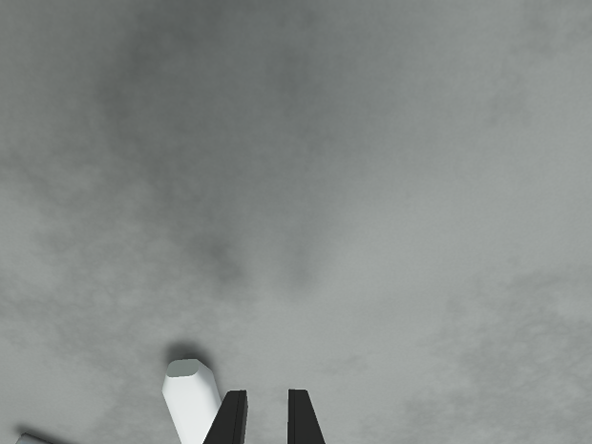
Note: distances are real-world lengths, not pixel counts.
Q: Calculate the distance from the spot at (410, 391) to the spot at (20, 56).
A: 14 centimetres
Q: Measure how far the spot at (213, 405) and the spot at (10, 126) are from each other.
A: 9.4 centimetres
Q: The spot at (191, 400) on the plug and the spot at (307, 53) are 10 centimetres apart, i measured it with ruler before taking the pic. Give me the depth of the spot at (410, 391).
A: 15.5 centimetres
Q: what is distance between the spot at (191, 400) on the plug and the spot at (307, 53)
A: 10 centimetres
